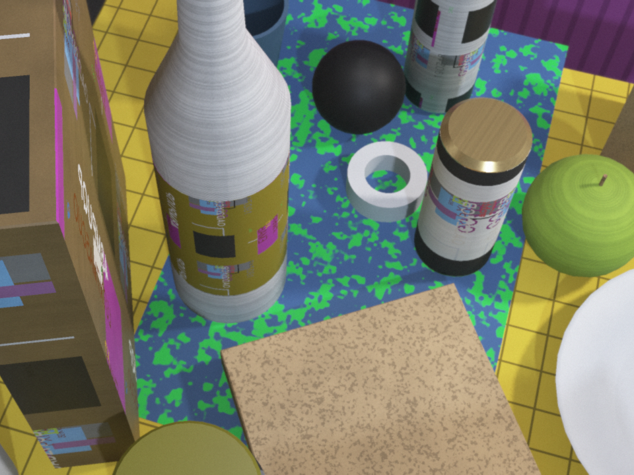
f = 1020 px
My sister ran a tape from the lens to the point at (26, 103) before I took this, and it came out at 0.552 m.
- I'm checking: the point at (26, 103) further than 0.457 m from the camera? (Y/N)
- Y
